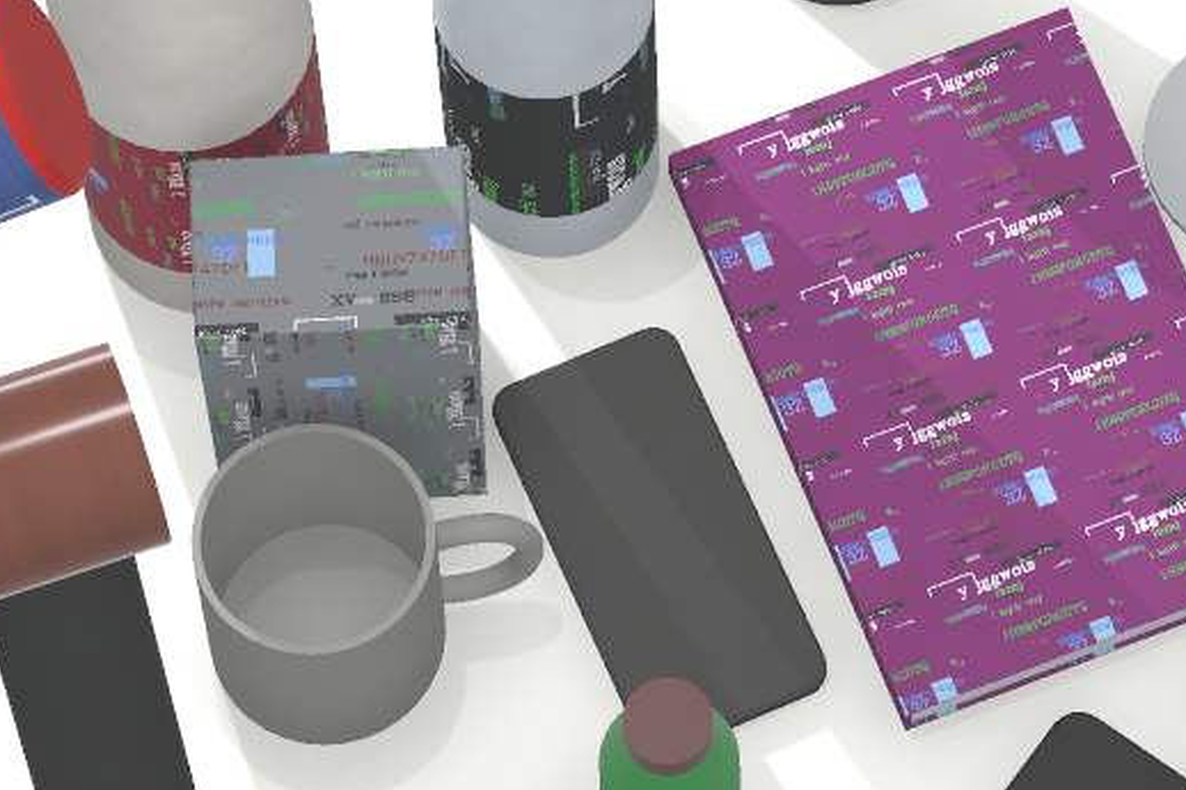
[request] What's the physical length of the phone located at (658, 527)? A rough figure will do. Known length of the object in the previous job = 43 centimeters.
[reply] 15 centimeters
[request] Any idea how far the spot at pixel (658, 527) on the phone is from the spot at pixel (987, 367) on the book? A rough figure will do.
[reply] 13 centimeters
